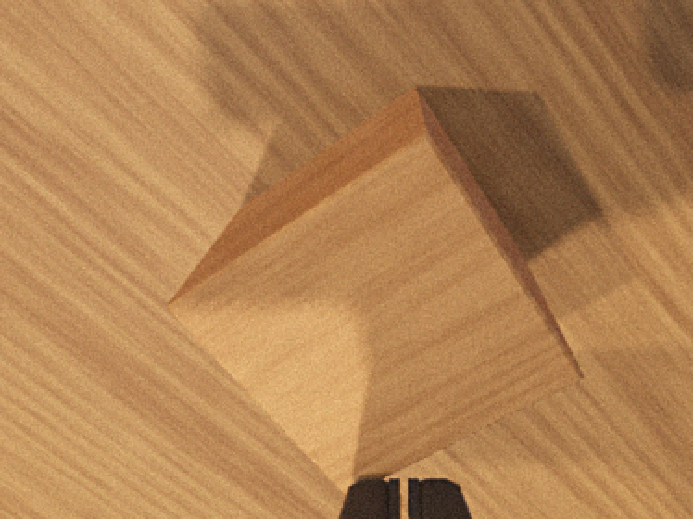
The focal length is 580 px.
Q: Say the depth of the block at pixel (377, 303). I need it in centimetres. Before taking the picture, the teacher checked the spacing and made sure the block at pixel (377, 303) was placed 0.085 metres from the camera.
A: 8.5 cm
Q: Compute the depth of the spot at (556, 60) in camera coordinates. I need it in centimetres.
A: roughly 11.3 cm
